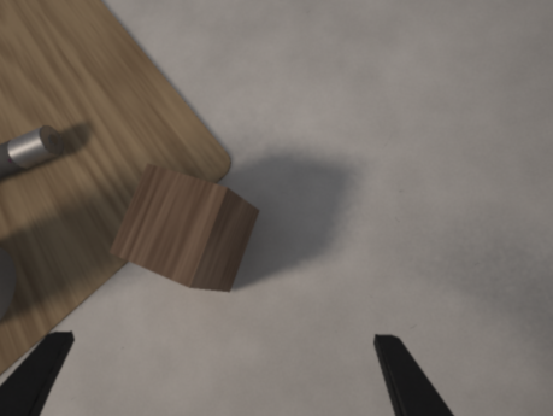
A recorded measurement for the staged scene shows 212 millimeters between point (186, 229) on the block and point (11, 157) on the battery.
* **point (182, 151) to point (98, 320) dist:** 144 millimeters
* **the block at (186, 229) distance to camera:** 235 millimeters
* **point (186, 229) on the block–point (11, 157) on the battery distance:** 212 millimeters
